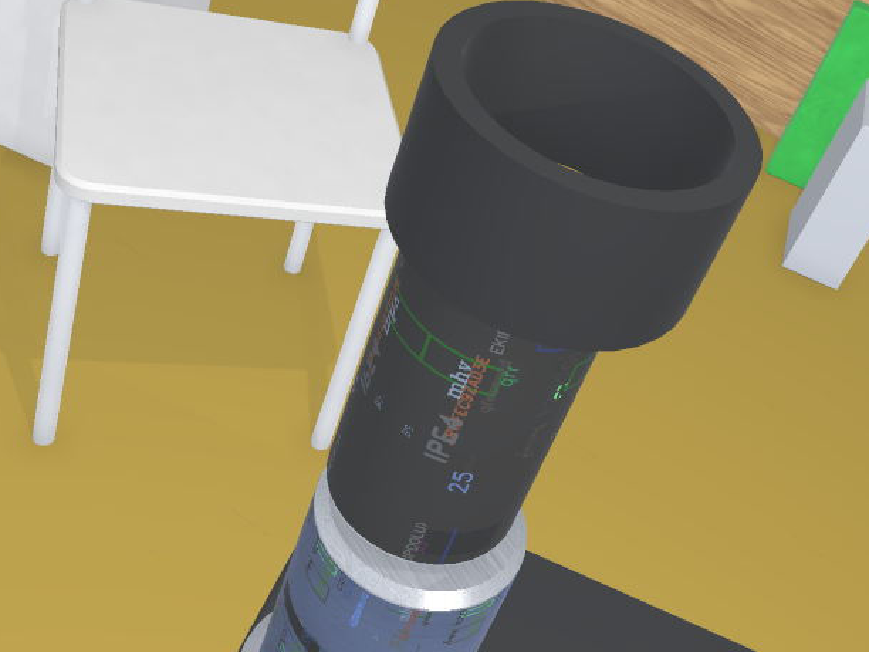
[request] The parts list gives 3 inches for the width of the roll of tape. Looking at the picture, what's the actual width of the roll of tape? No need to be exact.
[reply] 3 inches
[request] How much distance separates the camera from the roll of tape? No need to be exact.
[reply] 11 inches
